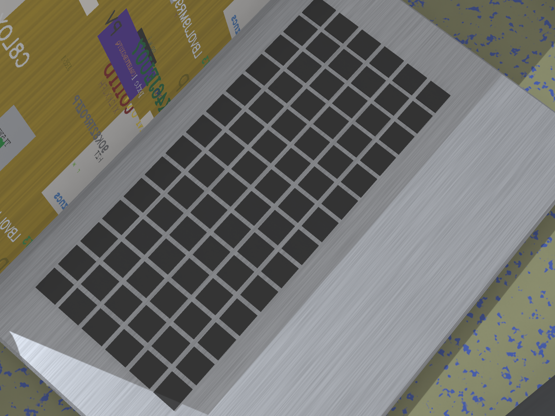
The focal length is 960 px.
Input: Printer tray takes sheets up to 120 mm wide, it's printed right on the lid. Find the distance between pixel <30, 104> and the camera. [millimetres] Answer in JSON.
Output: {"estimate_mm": 505}
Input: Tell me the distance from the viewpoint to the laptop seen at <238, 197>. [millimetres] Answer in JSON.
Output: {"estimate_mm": 591}
